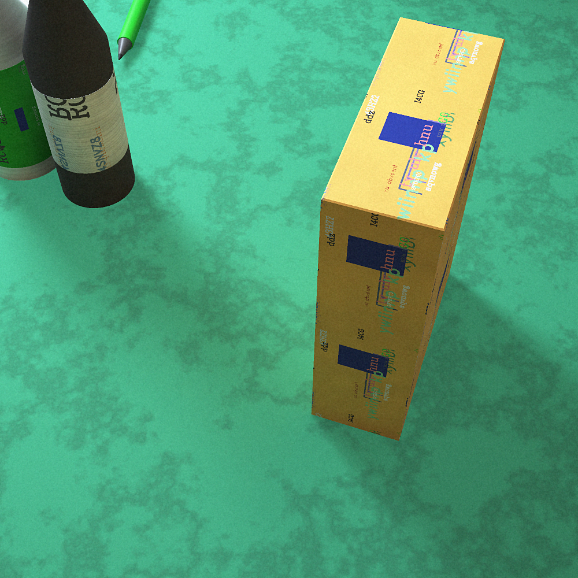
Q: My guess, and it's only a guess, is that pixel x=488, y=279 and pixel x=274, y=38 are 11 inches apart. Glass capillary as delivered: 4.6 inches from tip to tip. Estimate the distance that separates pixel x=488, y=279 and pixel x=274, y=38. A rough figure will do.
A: Roughly 13 inches
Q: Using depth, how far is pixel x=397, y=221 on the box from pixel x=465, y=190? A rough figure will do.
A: Roughly 5 inches
